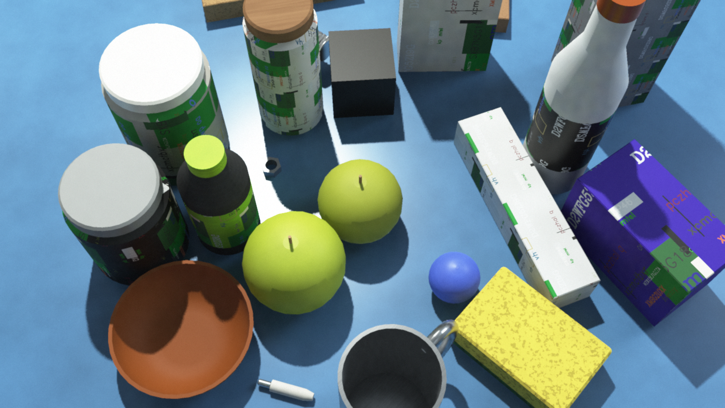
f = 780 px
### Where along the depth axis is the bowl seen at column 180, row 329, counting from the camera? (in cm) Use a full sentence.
The bowl seen at column 180, row 329 is at a depth of 64 centimetres.

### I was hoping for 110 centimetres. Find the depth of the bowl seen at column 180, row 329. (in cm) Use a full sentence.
Along the camera's viewing axis, the bowl seen at column 180, row 329 is 64 centimetres out.

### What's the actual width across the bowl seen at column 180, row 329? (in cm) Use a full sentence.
In reality, the bowl seen at column 180, row 329 is 11.4 centimetres wide.

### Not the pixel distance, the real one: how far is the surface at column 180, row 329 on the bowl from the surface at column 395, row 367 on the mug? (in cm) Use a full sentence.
As the crow flies, the surface at column 180, row 329 on the bowl to the surface at column 395, row 367 on the mug is 18.1 centimetres.

